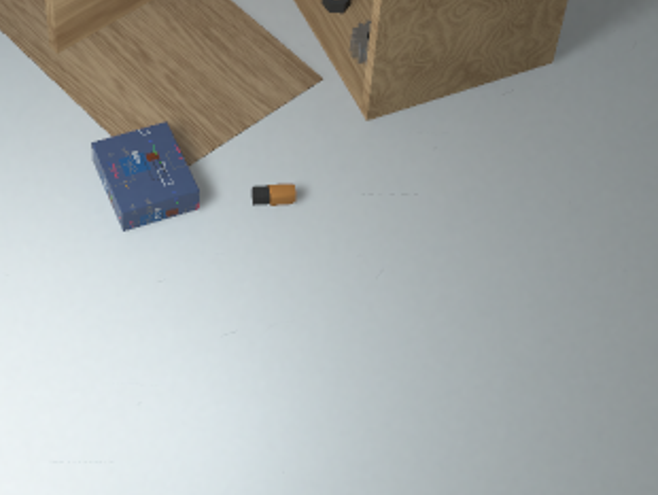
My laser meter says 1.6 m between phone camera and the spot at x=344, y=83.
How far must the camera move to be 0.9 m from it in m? 0.7 m
